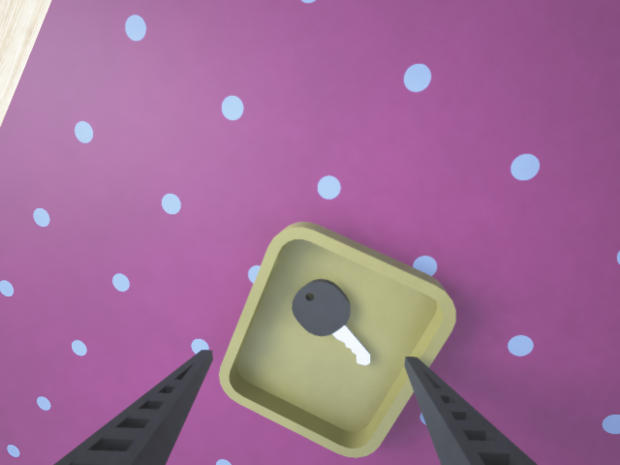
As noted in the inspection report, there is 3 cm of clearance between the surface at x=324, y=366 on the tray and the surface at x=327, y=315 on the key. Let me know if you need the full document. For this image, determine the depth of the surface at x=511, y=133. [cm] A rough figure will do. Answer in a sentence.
Seen from the camera, the surface at x=511, y=133 lies at a depth of 12 cm.
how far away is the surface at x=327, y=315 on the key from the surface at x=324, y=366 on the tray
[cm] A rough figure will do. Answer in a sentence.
Going straight from the surface at x=324, y=366 on the tray to the surface at x=327, y=315 on the key covers 3 cm.
